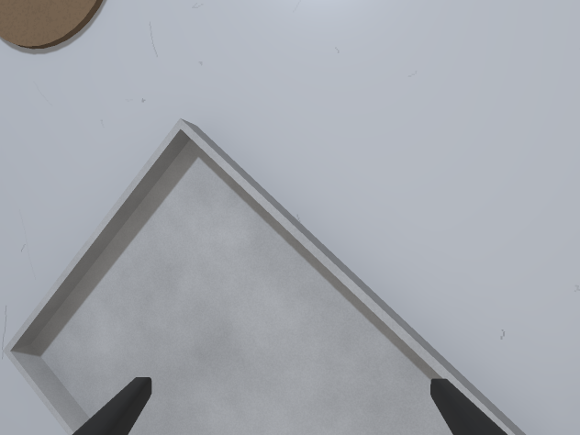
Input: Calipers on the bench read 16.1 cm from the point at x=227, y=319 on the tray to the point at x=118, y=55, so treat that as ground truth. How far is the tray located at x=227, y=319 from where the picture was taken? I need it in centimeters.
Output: 21.8 centimeters
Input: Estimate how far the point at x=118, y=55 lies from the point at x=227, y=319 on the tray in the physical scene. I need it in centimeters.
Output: 16.1 centimeters
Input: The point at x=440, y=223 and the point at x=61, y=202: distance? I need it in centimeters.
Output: 21.3 centimeters
